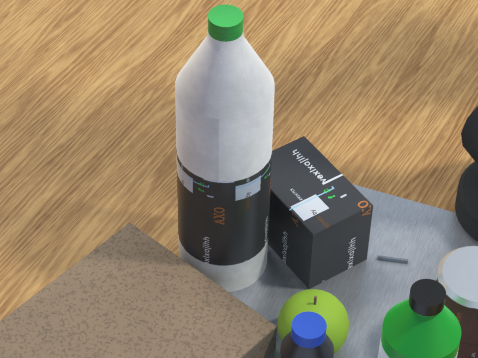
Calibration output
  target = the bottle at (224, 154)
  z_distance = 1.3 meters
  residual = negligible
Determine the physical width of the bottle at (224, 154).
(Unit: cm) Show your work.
Depth ≈ 130.0 cm (as stated)
Opposite edges: (176, 148), (271, 148)
Apparent size = 271 − 176 = 95 px
Focal length ≈ 1440 px
True size = depth × apparent size / focal length = 130.0 × 95 / 1440 = 8.6 cm
